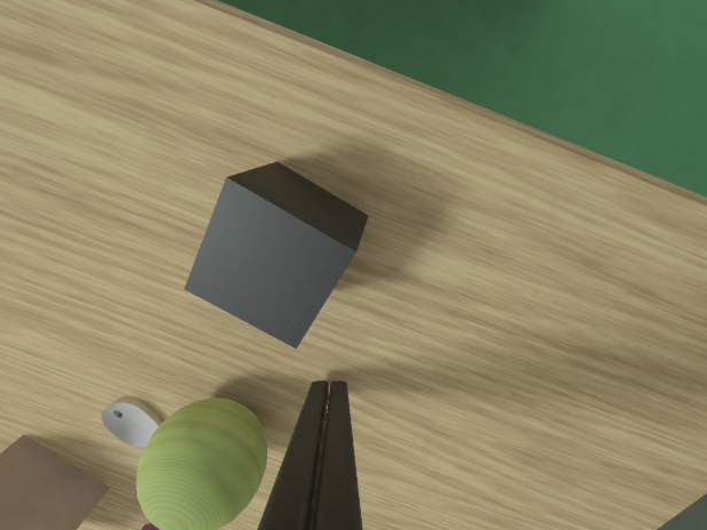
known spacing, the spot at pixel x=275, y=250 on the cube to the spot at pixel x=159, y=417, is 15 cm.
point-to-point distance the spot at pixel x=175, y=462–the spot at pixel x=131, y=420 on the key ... 7.4 cm
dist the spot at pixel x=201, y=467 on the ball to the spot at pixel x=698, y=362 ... 19.7 cm
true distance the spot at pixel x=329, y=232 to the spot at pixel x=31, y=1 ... 12.6 cm
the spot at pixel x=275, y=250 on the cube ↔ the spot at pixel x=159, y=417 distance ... 15 cm
